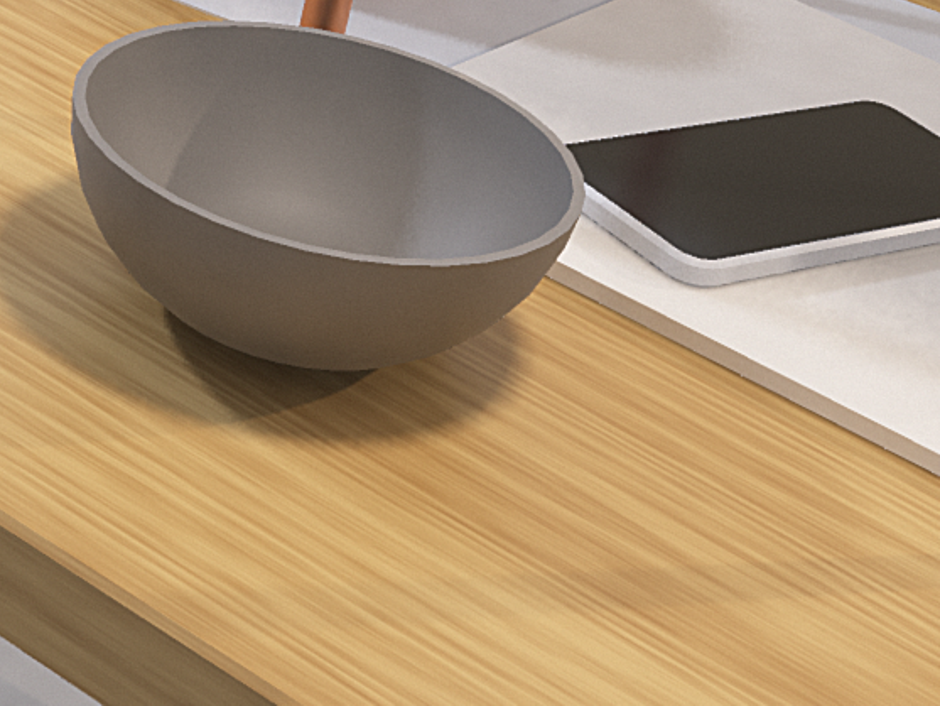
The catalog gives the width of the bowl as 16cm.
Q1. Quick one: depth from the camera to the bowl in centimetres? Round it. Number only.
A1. 107

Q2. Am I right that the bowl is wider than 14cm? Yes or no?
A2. Yes.

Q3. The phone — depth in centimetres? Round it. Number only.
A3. 114

